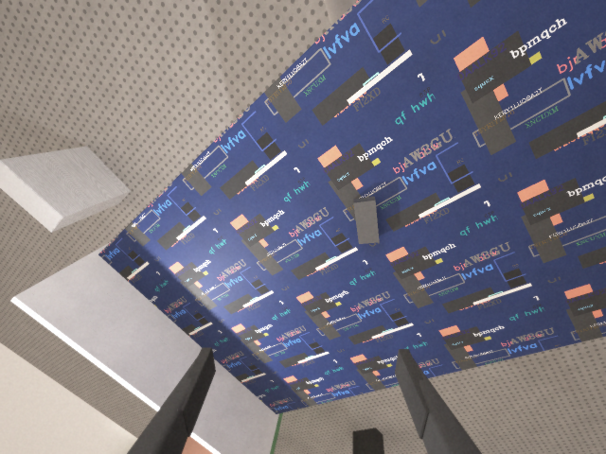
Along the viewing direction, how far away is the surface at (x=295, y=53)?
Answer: Its depth is about 1.088 meters.
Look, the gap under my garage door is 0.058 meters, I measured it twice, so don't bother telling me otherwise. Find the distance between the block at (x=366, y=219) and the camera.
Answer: Close to 0.385 meters.
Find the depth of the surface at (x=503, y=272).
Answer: 0.403 meters or so.
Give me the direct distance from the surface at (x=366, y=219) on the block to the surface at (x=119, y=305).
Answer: Around 0.565 meters.
